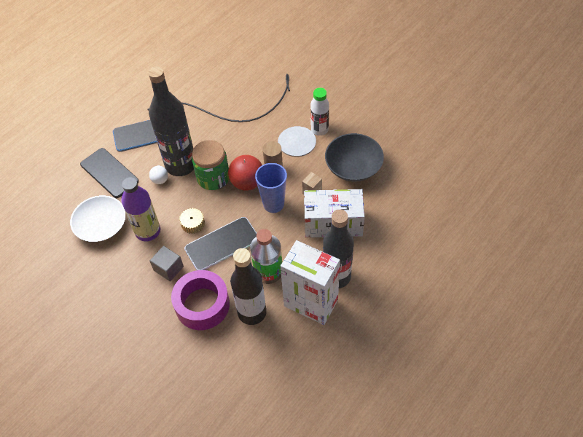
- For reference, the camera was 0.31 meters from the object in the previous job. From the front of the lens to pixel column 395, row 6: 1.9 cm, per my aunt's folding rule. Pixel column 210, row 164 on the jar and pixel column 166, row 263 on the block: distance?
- Around 0.24 meters
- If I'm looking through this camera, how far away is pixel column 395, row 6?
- About 1.92 meters, going by the photo. Is 1.9 cm a typo?
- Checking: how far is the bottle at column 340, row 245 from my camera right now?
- Around 1.32 meters
